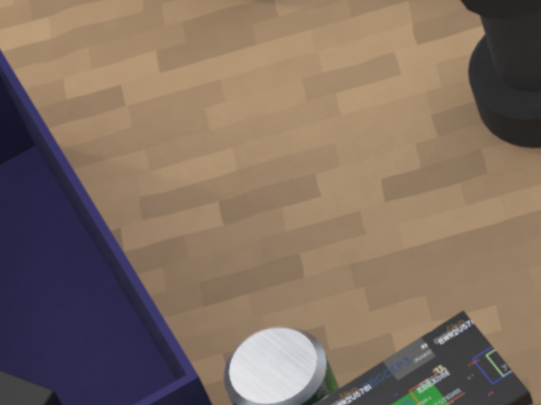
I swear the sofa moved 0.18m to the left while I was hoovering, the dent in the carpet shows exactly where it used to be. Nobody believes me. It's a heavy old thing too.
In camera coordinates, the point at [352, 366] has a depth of 1.72m.
